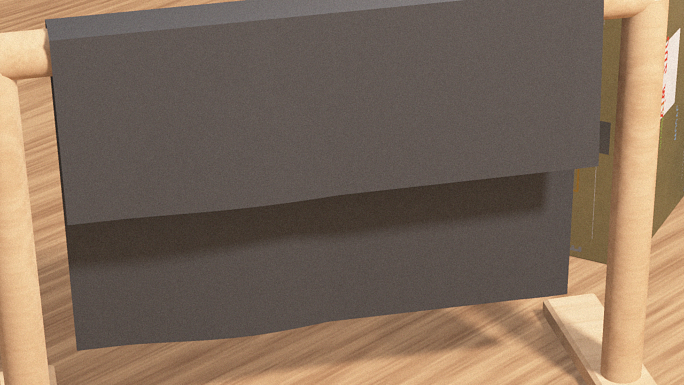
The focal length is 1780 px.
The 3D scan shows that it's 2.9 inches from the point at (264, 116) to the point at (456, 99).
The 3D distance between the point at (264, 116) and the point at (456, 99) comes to 2.9 inches.
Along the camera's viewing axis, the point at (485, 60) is 26.4 inches out.
